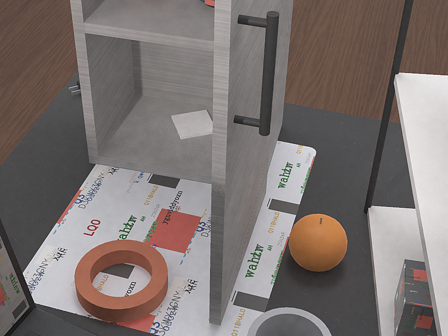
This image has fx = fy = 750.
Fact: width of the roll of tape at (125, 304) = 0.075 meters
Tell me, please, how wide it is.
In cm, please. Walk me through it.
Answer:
Physical size = 7.5 cm, as given
There's nothing to calculate: the width is 7.5 cm.
